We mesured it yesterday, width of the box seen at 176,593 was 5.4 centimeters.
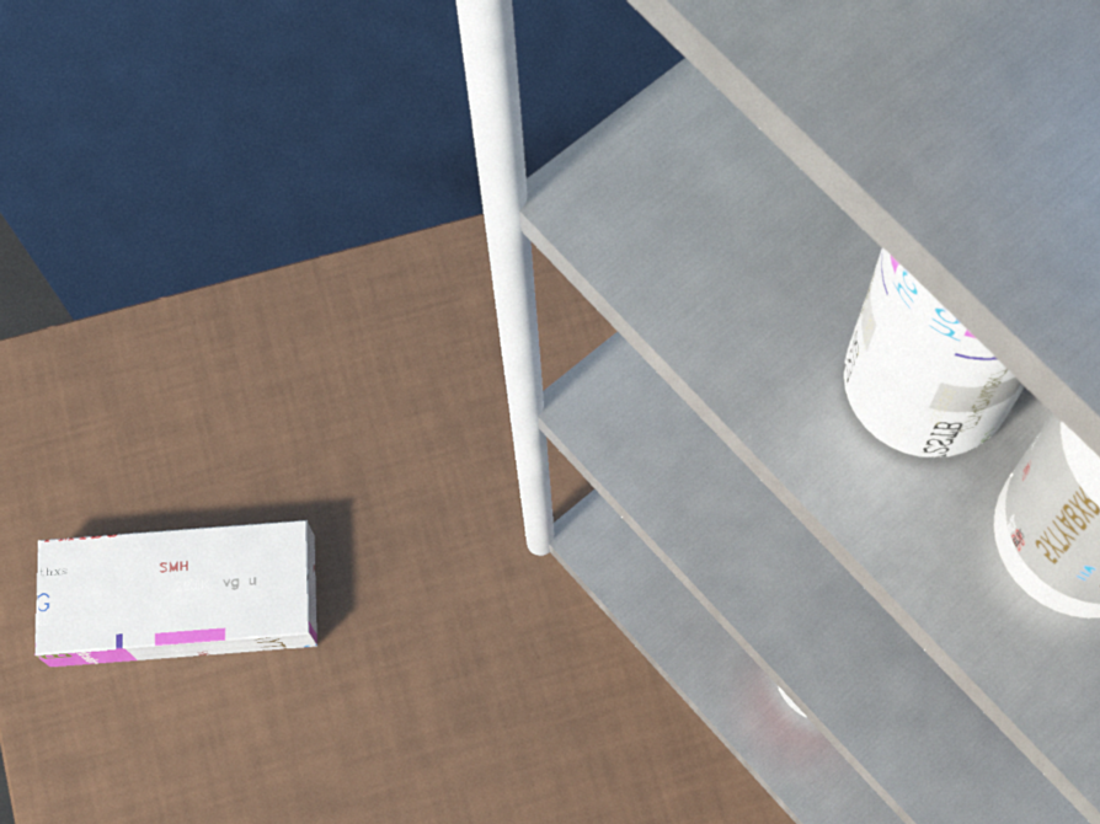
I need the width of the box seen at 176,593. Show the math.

Physical size = 5.4 cm (as stated)
No estimate is needed, so the answer is 5.4 cm.
